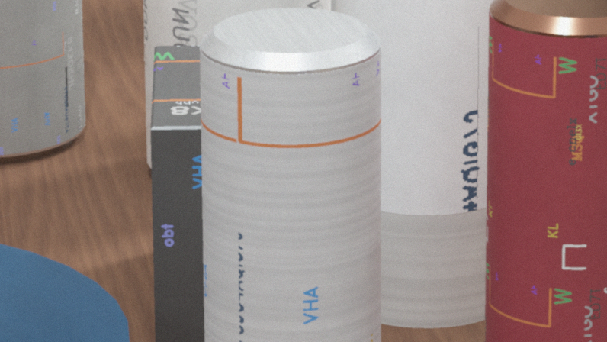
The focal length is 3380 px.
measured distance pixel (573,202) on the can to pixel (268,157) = 10 cm.
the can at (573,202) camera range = 101.2 cm.
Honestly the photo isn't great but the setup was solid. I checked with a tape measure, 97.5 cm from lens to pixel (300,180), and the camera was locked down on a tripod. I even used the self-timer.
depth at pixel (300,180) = 97.5 cm.
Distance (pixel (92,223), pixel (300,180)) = 25.7 cm.
